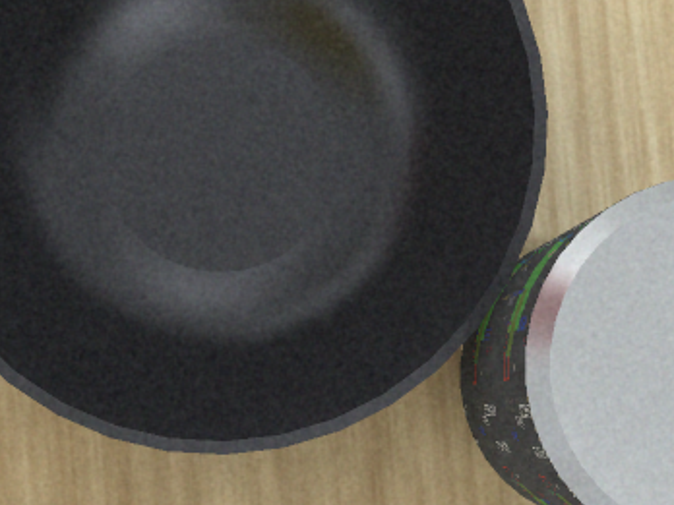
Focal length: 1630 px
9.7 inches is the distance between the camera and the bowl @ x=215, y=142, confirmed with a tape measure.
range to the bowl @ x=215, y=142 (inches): 9.7
